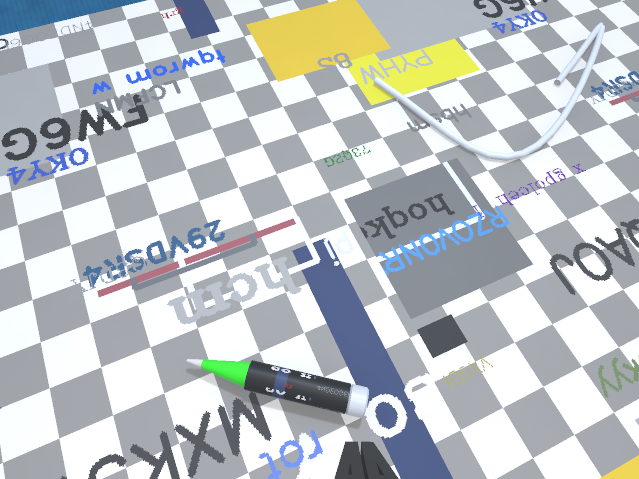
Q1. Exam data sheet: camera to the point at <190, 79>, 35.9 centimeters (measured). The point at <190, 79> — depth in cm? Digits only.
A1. 35.9

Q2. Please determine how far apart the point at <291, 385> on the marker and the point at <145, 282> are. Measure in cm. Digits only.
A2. 10.9

